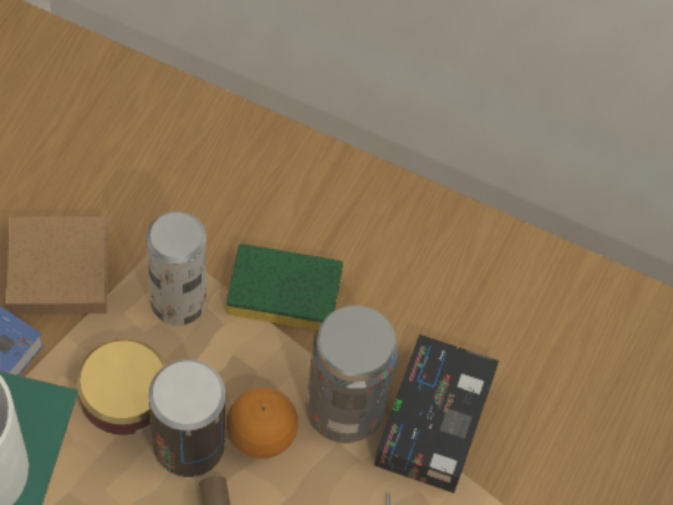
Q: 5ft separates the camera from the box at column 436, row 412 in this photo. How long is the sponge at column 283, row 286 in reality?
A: 0.3ft
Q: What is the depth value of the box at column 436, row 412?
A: 5ft
